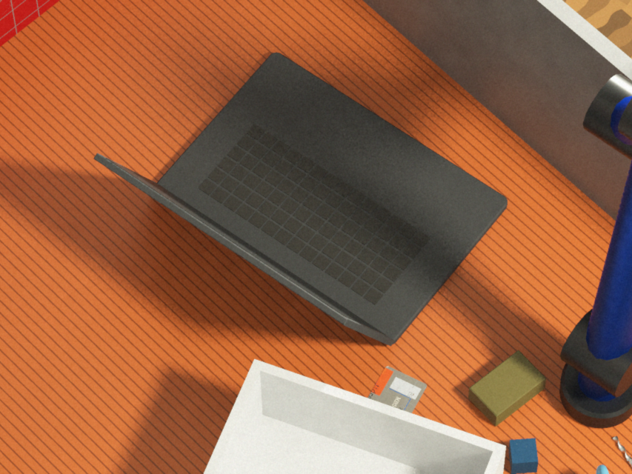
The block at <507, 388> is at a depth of 3.61 meters.
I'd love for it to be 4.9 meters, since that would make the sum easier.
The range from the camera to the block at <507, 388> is 3.61 meters.
